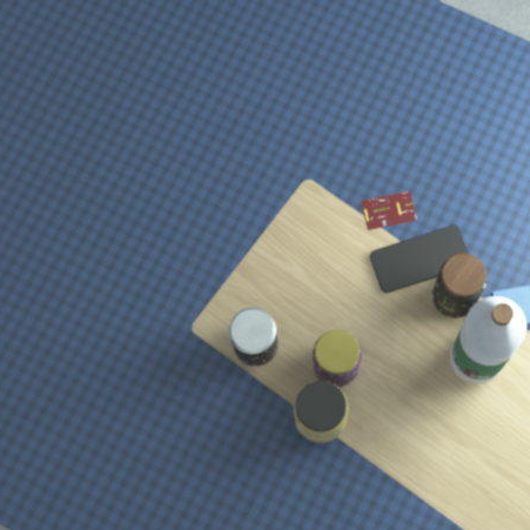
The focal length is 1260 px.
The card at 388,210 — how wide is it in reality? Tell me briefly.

Roughly 0.05 meters.

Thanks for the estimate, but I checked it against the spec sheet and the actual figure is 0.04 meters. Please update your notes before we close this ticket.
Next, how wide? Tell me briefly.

0.04 meters

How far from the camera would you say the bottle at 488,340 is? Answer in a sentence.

The depth is 1.43 meters.

